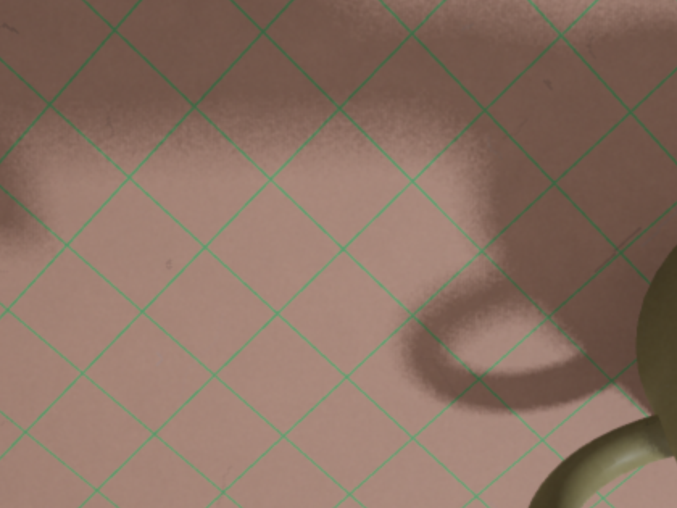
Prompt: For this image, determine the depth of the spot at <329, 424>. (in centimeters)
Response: 23.3

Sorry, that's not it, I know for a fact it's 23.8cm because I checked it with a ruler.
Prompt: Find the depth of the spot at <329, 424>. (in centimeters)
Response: 23.8

